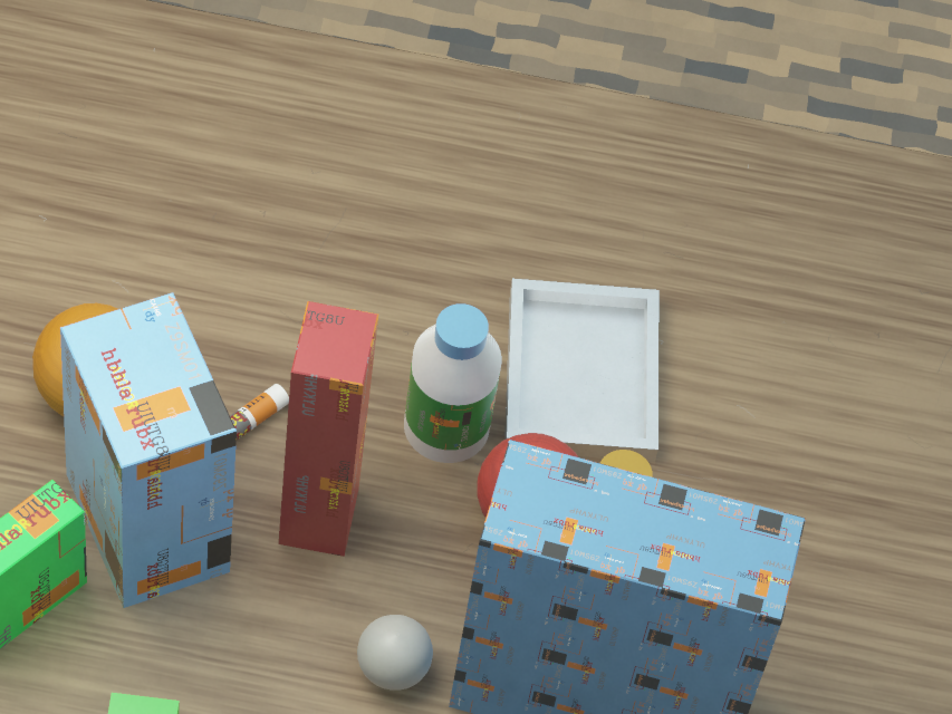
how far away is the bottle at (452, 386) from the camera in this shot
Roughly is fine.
179 centimeters

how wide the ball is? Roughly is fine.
4 centimeters

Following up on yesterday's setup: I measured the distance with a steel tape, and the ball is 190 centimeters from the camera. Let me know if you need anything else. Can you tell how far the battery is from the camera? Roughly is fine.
202 centimeters

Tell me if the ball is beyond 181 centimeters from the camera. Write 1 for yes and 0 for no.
1

